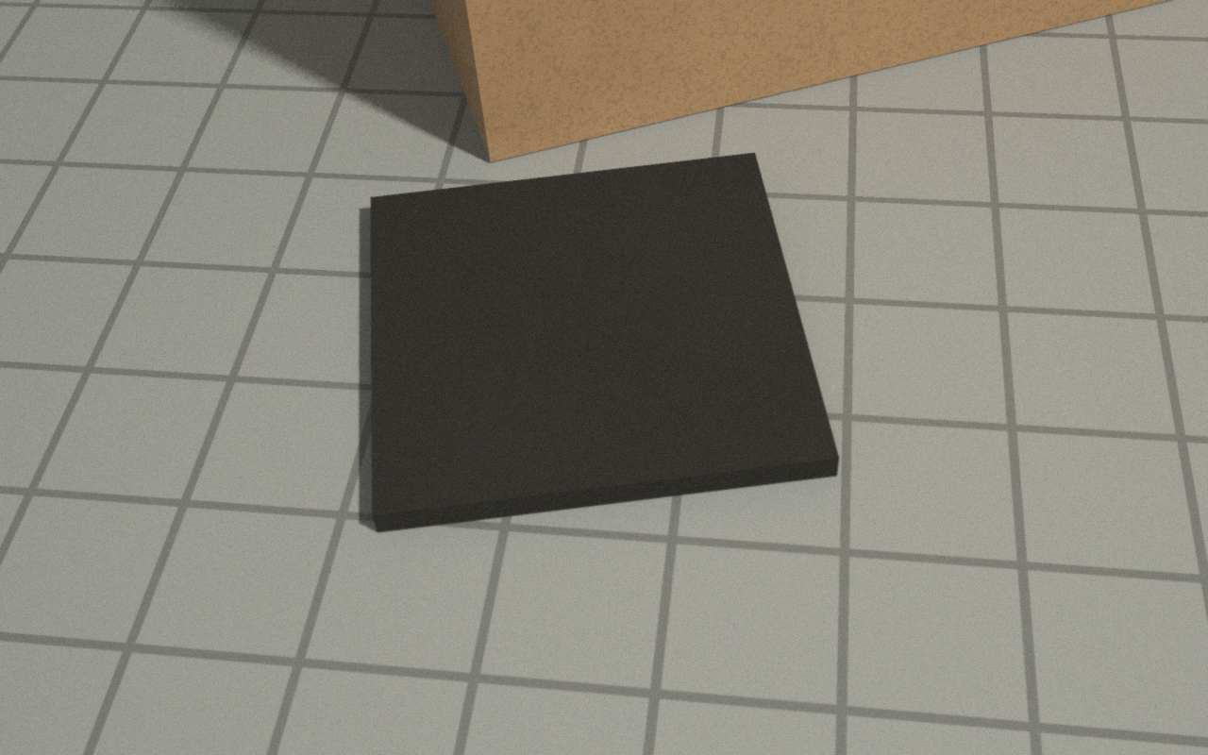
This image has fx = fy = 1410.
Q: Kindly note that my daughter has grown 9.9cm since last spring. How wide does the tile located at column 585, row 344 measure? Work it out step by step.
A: Depth: about 34.7 cm
Opposite edges: (371, 365), (798, 312)
Apparent span = sqrt((798 - 371)^2 + (365 - 312)^2) = 430 px
Real span = depth * apparent span / focal length = 34.7 * 430 / 1410 = 10.6 cm
